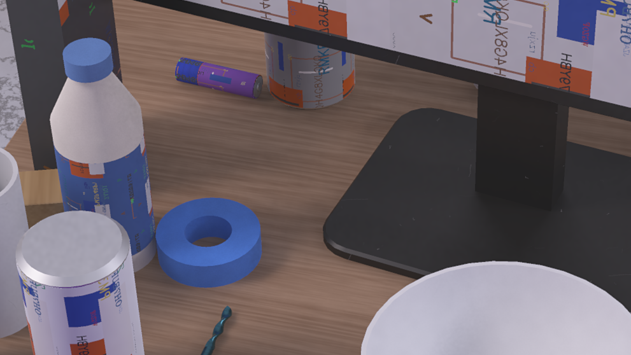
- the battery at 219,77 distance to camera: 133.7 cm
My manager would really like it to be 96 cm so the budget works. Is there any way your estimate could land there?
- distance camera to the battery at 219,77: 133.7 cm
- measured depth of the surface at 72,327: 103 cm
